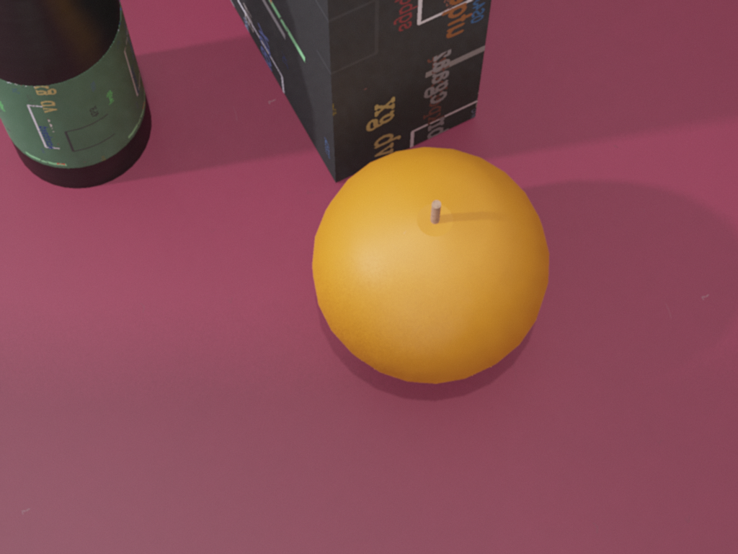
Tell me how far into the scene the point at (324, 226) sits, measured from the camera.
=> 42.8 cm
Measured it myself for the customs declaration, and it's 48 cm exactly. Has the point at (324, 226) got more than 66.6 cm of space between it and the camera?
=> no
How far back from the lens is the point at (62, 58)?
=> 46.3 cm
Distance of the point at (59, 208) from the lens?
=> 54 cm
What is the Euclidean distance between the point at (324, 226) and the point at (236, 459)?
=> 8.7 cm
